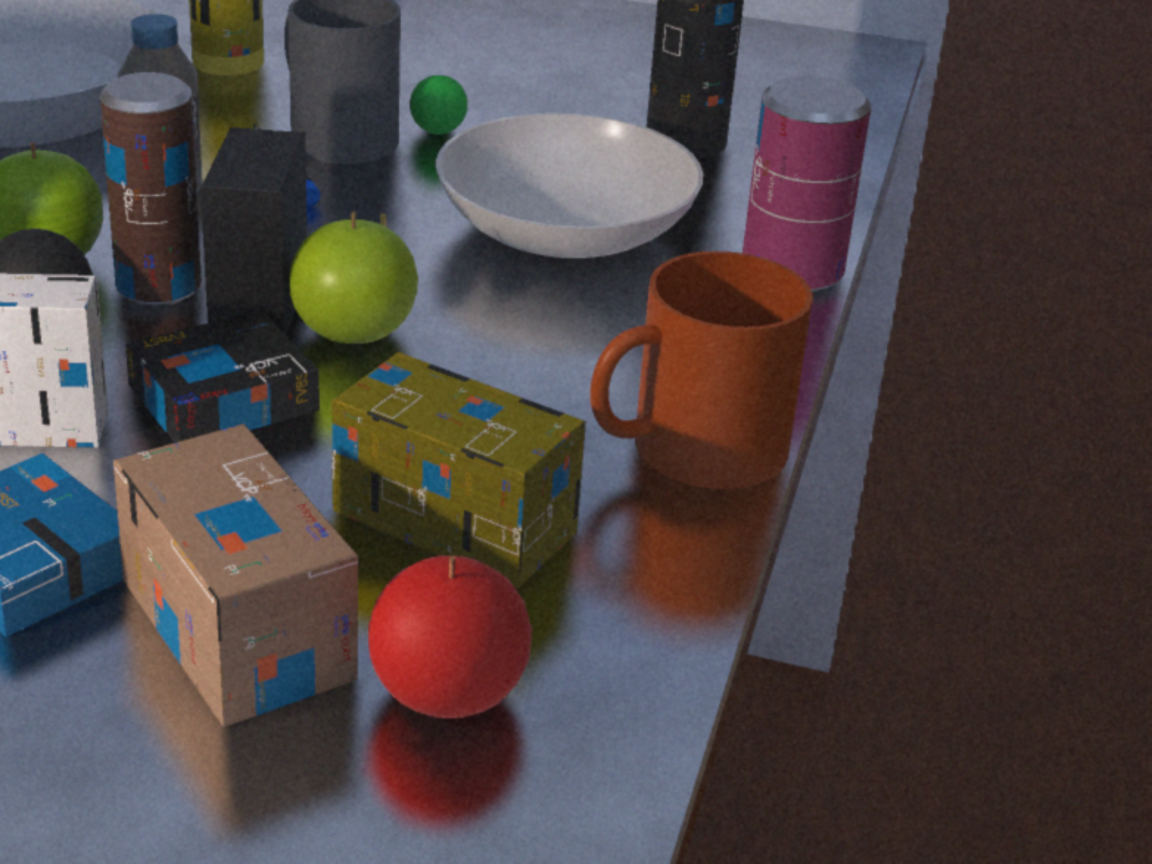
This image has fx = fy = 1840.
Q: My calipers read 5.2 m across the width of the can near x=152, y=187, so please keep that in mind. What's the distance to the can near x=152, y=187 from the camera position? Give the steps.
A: 5.2 m can't be right, so I'll go by the picture.
Actual span: about 5.2 cm
Edges: (108, 191), (196, 187)
Span in pixels = sqrt((196 - 108)^2 + (191 - 187)^2) = 88 px
Depth = focal length * actual span / span in pixels = 1840 * 5.2 / 88 = 108.7 cm
